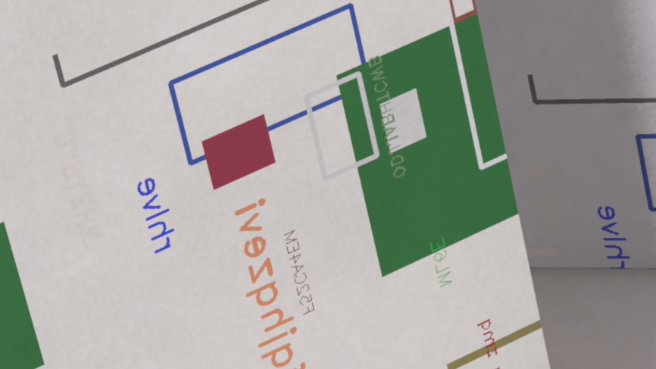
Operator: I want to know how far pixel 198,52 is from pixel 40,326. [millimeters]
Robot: 41 mm
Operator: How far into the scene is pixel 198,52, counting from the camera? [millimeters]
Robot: 434 mm
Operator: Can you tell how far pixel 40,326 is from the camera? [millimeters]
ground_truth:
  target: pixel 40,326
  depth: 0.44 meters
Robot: 440 mm
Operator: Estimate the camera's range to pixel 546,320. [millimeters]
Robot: 632 mm
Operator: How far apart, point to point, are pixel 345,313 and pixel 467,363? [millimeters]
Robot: 23 mm
